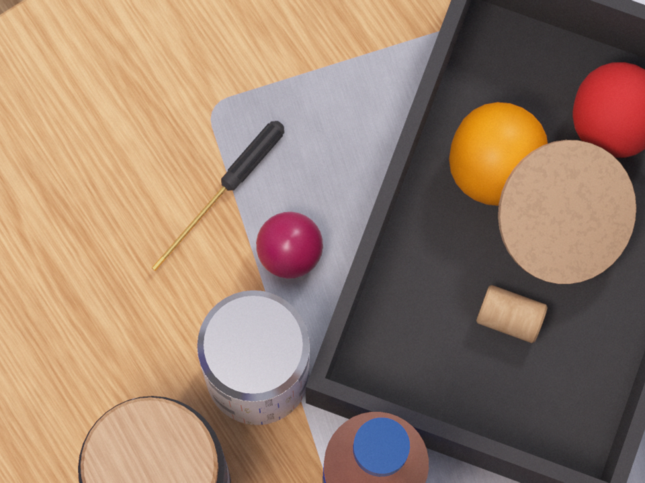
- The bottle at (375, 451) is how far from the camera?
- Approximately 1190 mm.
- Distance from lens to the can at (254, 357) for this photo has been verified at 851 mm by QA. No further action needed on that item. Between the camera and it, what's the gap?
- 851 mm.
